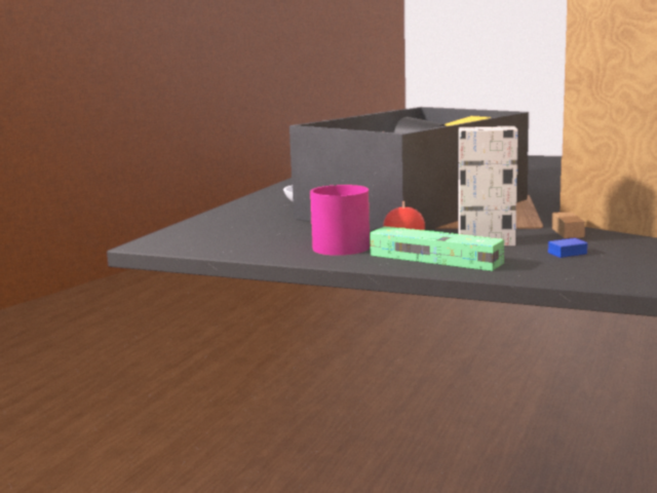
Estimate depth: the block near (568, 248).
It's 4.2 feet away.

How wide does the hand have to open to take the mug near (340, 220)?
I'd put it at 0.3 feet.

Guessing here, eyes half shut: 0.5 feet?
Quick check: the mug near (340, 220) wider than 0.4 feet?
No.

